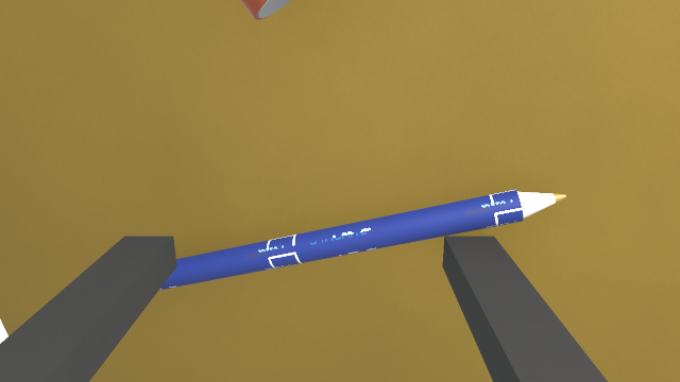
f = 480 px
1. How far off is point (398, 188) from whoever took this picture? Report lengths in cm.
12.9 cm.
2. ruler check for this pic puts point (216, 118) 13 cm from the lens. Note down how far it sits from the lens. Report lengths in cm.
13 cm.
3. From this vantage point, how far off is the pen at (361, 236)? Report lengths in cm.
12.7 cm.
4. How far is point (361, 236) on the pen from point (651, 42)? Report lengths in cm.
8.2 cm.
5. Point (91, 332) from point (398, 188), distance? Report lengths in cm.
7.9 cm.
